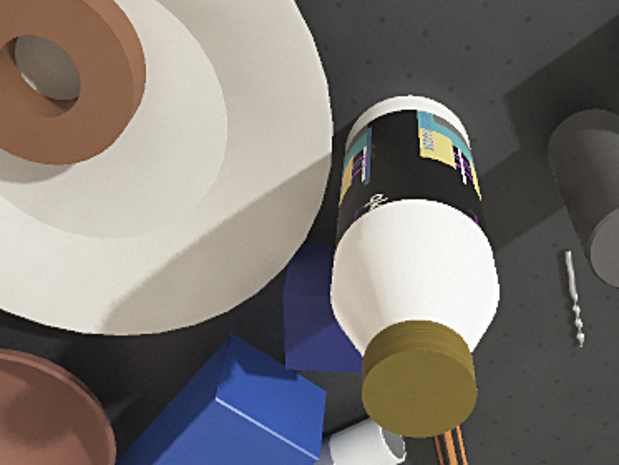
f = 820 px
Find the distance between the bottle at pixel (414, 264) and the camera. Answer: 0.229 metres
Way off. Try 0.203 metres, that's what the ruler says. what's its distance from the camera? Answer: 0.203 metres
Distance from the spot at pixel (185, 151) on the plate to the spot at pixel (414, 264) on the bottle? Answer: 0.13 metres
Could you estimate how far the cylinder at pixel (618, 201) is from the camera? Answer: 0.231 metres
